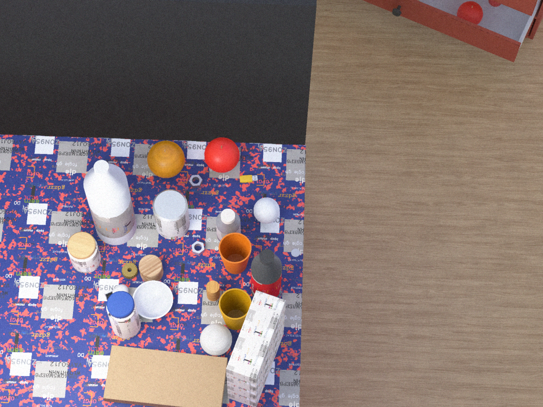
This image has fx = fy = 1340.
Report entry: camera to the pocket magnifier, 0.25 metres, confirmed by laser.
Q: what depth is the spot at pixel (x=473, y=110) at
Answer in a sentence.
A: The distance between the lens and the spot at pixel (x=473, y=110) is 3.92 metres.
